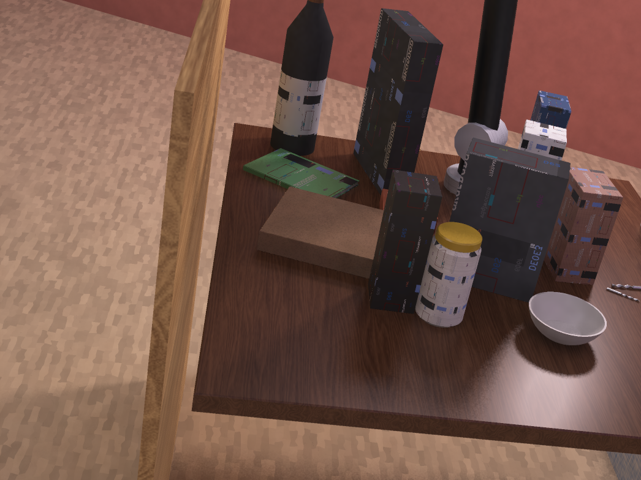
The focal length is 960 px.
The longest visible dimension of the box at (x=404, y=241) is 0.21 m.
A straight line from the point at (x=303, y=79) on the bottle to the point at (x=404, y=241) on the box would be 0.54 m long.
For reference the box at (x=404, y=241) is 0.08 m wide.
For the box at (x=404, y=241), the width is 0.08 m.
